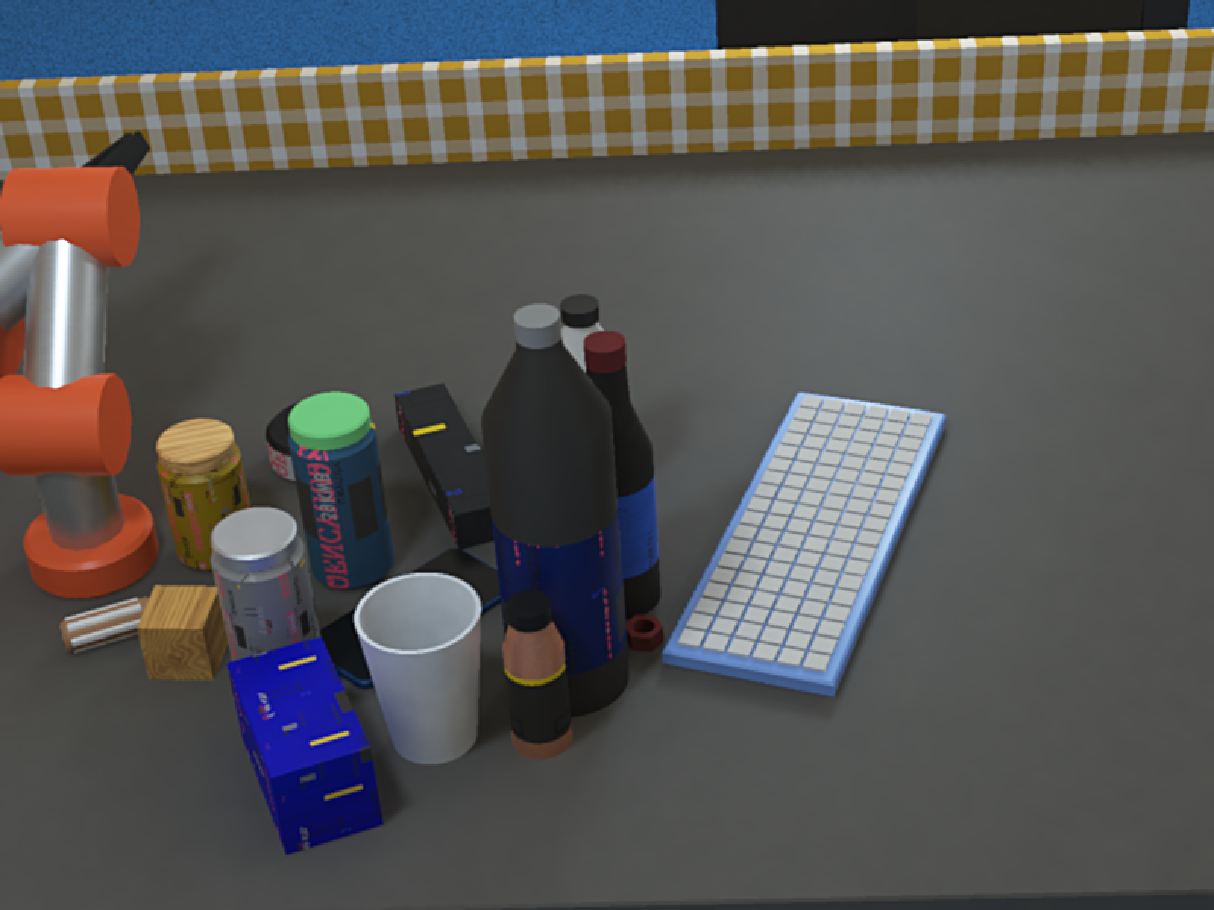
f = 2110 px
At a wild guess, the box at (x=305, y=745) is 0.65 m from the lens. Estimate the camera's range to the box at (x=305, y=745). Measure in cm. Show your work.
True size ~ 8.1 cm
Edges: (252, 761), (360, 725)
Size in the image = sqrt((360 - 252)**2 + (761 - 725)**2) = 114 px
Distance from the camera = focal length * true size / size in the image = 2110 * 8.1 / 114 = 149.9 cm
